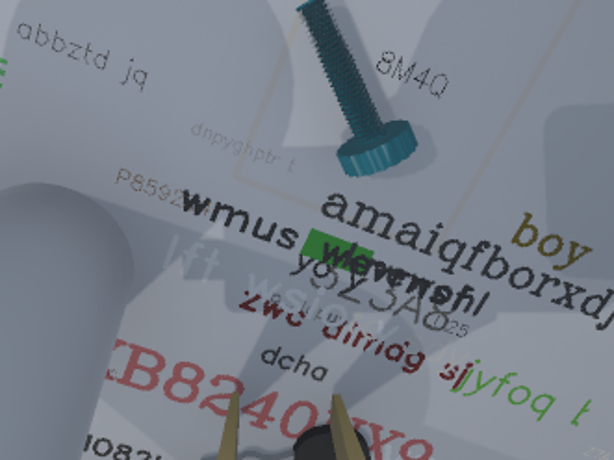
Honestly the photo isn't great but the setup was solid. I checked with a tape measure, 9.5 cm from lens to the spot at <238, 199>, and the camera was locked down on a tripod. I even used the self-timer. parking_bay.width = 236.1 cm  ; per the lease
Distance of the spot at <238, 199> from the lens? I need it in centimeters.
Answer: 9.5 cm
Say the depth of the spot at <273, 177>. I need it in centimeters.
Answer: Around 9.4 cm
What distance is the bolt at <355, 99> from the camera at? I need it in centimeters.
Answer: Around 8 cm
